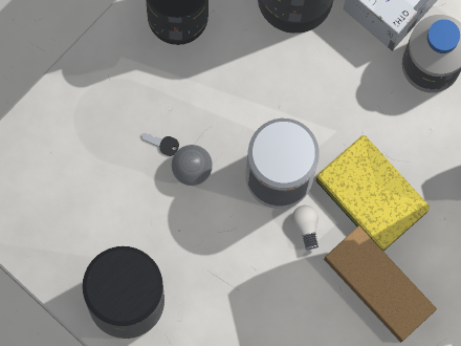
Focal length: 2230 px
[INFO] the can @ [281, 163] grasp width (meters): 0.06
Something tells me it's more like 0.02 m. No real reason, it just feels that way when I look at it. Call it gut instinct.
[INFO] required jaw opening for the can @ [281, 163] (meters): 0.06
